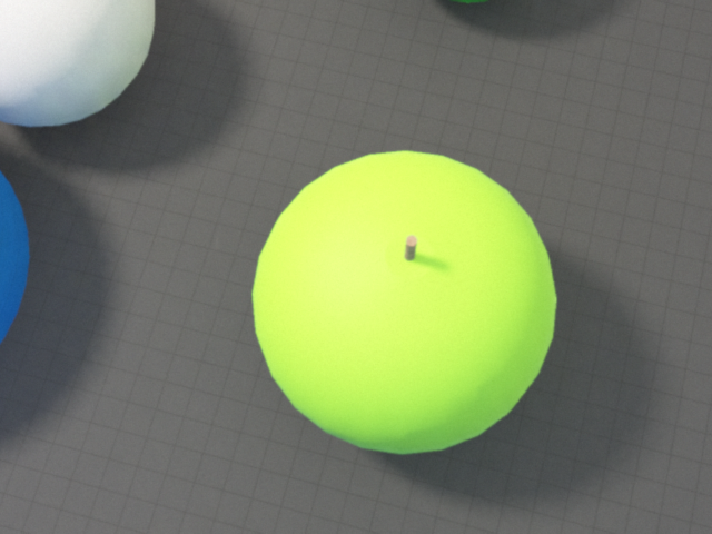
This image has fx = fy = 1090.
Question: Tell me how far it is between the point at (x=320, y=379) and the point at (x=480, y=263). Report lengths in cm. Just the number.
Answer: 4.5

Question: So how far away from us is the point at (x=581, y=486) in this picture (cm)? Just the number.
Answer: 29.4

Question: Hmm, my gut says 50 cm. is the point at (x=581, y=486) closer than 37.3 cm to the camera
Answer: Yes

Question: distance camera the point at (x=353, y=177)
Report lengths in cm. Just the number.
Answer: 25.7

